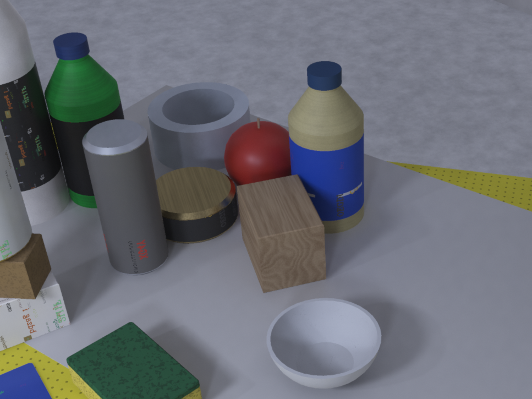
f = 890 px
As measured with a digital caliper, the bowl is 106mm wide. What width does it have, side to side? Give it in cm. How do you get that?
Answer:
Actual size = 10.6 cm, as given
So the width is 10.6 cm.
